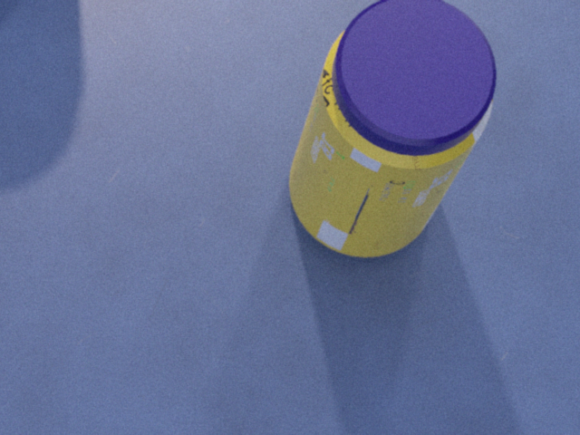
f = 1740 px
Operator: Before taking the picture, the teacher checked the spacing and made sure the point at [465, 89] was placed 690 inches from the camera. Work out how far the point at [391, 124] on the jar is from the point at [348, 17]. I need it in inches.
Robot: 7.2 inches
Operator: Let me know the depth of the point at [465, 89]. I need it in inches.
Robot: That 690 inches doesn't fit this picture. I'd estimate 25.8 inches.
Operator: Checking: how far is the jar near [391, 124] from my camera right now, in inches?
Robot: 25.5 inches
